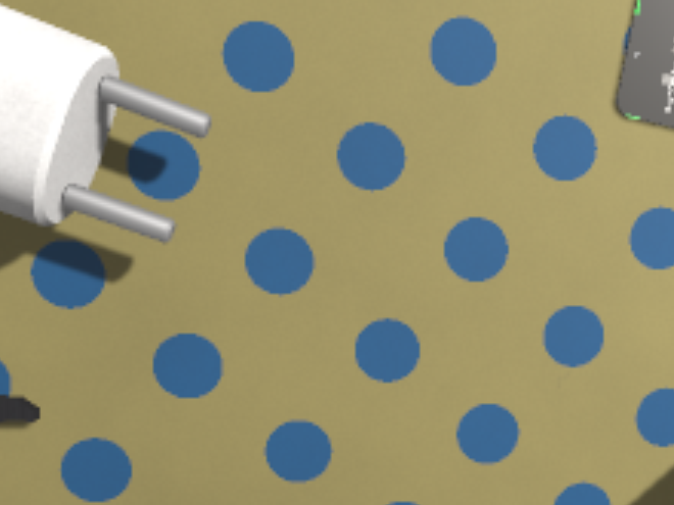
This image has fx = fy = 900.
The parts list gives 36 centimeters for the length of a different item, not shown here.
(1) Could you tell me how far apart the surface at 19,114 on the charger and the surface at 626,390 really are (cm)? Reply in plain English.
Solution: Somewhere around 11.7 centimeters.
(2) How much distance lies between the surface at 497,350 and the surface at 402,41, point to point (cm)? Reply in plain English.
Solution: It comes to 6.2 centimeters.
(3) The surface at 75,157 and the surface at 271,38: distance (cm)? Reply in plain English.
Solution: 4 centimeters
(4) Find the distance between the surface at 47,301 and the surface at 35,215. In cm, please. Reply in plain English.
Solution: 2.6 centimeters
